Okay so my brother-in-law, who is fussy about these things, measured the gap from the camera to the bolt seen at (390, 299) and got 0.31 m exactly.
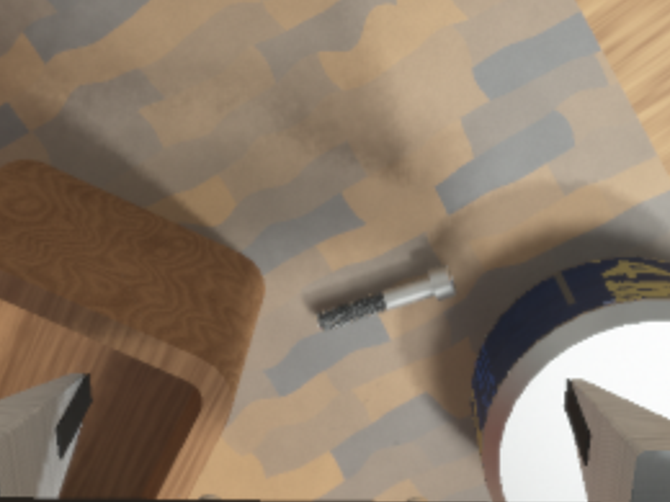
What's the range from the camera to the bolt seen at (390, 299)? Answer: 0.31 m
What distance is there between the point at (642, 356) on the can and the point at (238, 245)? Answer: 0.145 m
